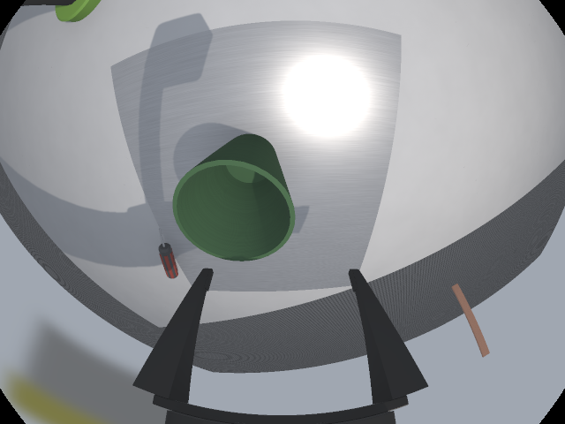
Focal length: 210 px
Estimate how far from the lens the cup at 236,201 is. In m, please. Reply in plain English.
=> The camera is 0.186 m from the cup at 236,201.
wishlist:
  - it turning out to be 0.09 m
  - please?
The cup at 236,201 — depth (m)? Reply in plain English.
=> I'd estimate 0.186 m.
